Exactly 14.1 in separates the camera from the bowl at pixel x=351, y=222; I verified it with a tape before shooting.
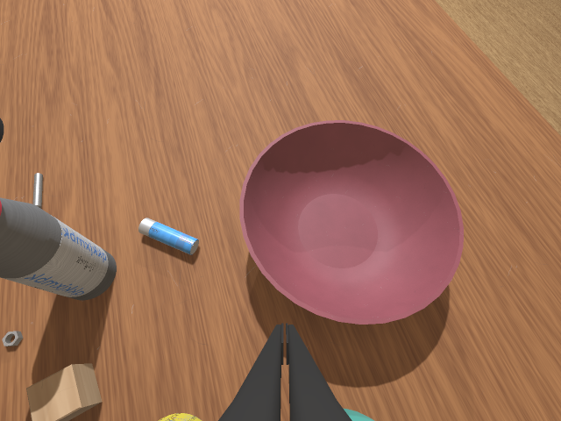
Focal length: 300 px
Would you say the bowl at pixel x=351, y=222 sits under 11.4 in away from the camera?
no
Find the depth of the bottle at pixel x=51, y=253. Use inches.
roughly 9 in
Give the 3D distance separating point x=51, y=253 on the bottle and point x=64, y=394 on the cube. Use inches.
roughly 4.7 in
